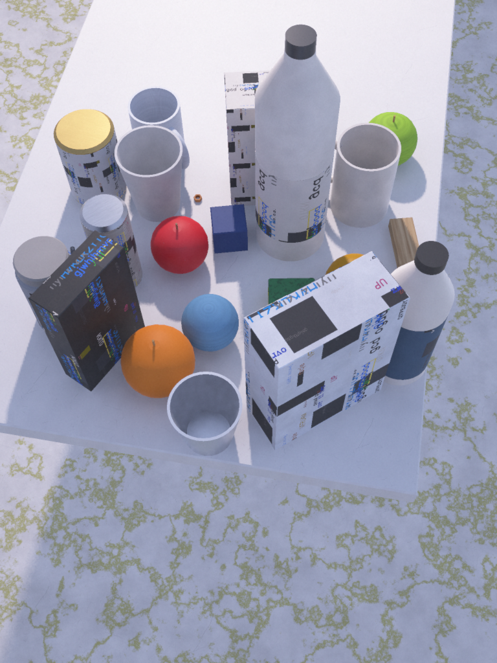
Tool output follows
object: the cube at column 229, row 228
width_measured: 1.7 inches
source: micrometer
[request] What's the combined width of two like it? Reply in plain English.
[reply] That would be 3.4 inches.
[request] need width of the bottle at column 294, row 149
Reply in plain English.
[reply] 3.4 inches wide.
